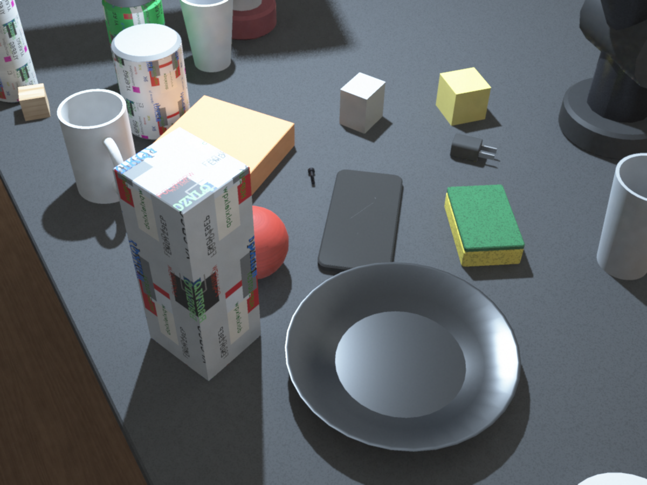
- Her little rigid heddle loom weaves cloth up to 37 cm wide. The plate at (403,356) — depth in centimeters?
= 68.1
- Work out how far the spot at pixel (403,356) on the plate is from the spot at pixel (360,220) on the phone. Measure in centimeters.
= 16.9
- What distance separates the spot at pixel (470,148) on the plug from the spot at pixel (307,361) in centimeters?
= 33.6
